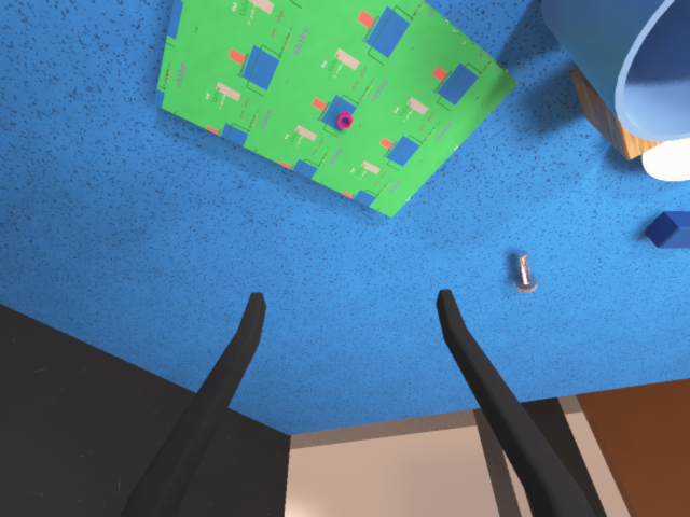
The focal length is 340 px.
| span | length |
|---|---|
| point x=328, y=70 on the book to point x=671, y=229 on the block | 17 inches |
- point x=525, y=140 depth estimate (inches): 13
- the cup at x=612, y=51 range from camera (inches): 7
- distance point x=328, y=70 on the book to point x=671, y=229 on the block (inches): 17
